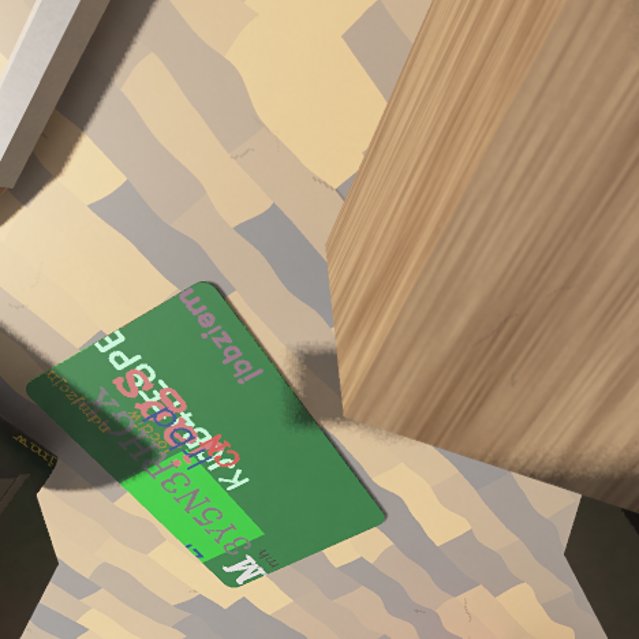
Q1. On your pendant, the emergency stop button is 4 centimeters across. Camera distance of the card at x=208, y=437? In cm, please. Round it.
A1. About 13 centimeters.

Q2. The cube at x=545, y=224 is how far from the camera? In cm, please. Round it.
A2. About 4 centimeters.

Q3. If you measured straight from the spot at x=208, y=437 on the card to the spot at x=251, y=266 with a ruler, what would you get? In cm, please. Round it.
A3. About 5 centimeters.

